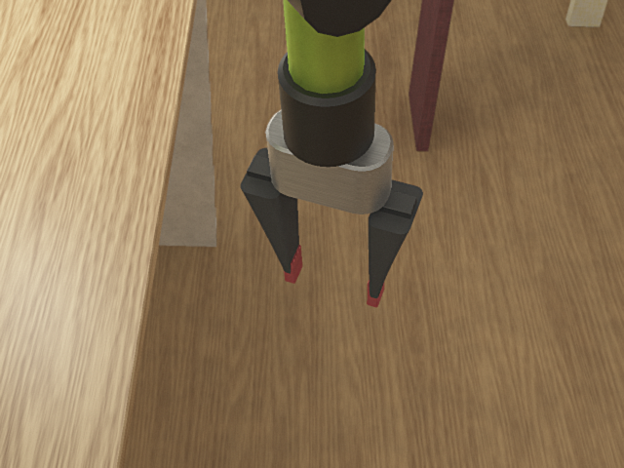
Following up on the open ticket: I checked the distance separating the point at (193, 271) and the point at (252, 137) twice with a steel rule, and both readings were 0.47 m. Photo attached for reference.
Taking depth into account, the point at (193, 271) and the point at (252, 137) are 0.47 m apart.
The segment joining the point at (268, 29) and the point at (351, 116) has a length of 2.21 m.
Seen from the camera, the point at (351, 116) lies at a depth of 0.48 m.
